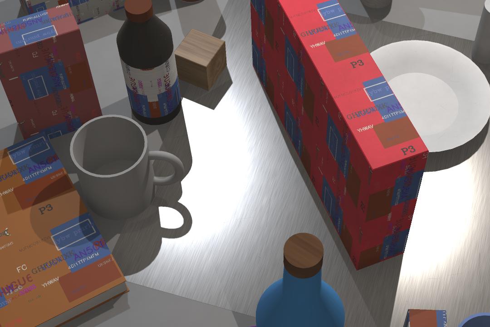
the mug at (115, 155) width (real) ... 0.118 m
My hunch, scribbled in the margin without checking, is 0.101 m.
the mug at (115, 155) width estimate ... 0.118 m
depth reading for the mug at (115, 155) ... 1.063 m
